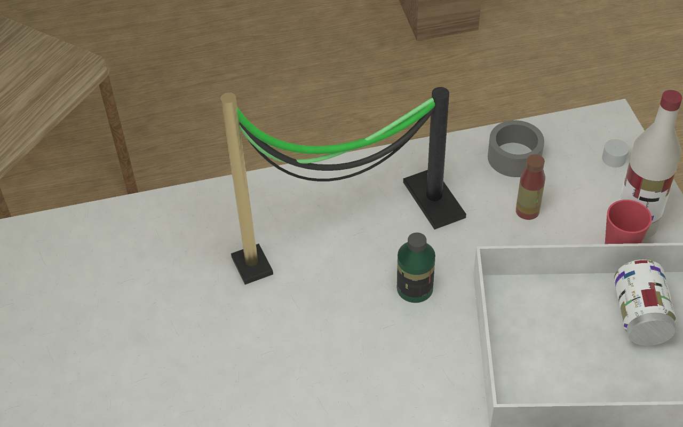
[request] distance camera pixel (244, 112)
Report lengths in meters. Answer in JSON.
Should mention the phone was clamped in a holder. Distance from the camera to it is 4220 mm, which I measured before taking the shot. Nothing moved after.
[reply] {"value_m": 4.22}
